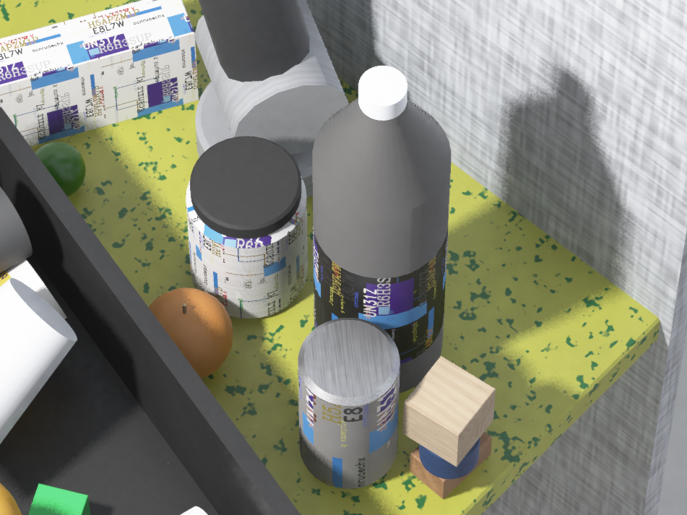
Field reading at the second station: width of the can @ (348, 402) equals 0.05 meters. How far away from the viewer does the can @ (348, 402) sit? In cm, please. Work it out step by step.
Physical size ≈ 5.0 cm (as stated)
Edges: (298, 403), (398, 403)
Apparent size = 398 − 298 = 100 px
Focal length ≈ 3630 px
Distance = focal length × physical size ÷ apparent size = 3630 × 5.0 ÷ 100 = 181.5 cm
